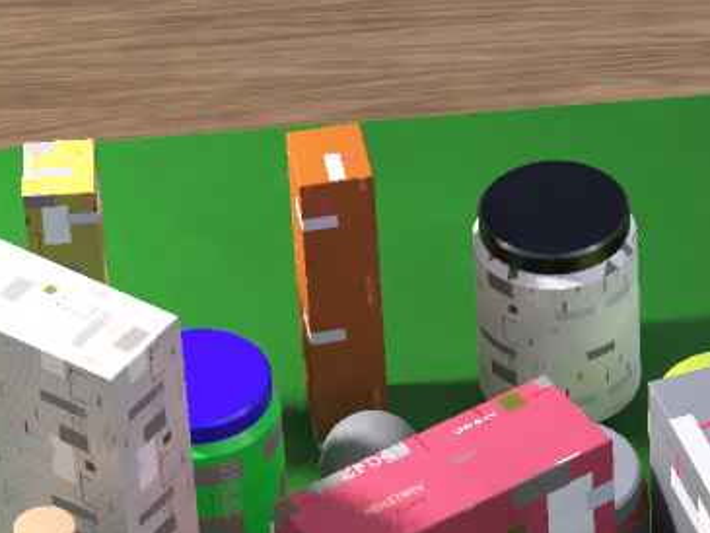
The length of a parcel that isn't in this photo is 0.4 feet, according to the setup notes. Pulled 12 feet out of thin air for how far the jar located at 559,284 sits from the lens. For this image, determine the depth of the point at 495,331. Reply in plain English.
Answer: I'd say 10.9 feet.
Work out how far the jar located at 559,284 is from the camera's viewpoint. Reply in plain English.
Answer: It's roughly 10.7 feet from the lens.
